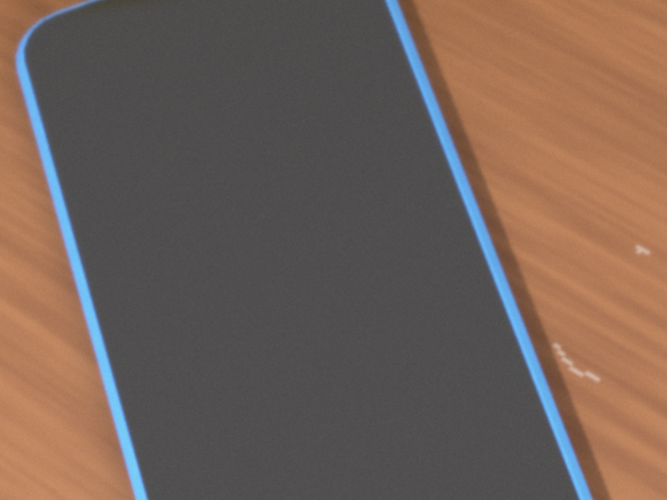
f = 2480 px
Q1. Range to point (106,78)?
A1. Seen from the camera, point (106,78) lies at a depth of 48.7 cm.

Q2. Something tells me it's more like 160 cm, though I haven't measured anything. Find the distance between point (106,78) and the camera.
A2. The distance from the camera to point (106,78) is 48.7 cm.

